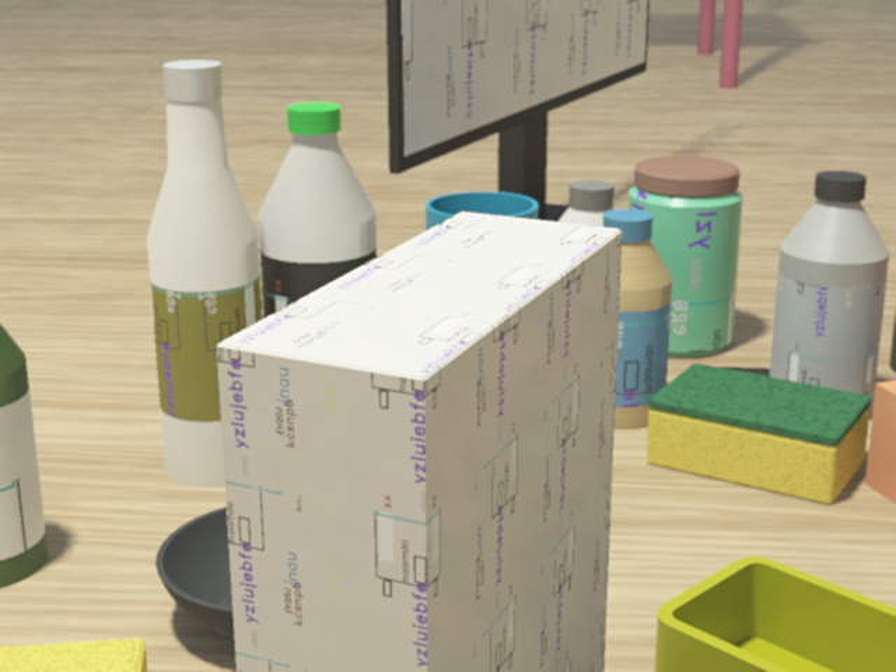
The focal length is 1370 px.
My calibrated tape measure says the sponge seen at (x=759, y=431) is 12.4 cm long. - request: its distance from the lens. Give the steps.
Real size ≈ 12.4 cm (from the question)
Opposite edges: (649, 412), (863, 452)
Size in the image = √((863 − 649)² + (452 − 412)²) = 218 px
Distance = focal length × real size ÷ size in the image = 1370 × 12.4 ÷ 218 = 77.9 cm
